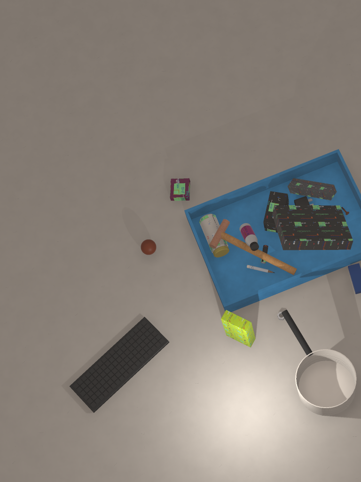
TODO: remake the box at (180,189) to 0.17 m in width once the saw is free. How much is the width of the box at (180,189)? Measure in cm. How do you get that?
Distance ~ 413.7 cm
Edge pixels: (170, 189), (189, 189)
Apparent size = 189 - 170 = 19 px
Focal length ~ 1120 px
Actual size = distance * apparent size / focal length = 413.7 * 19 / 1120 = 7.0 cm
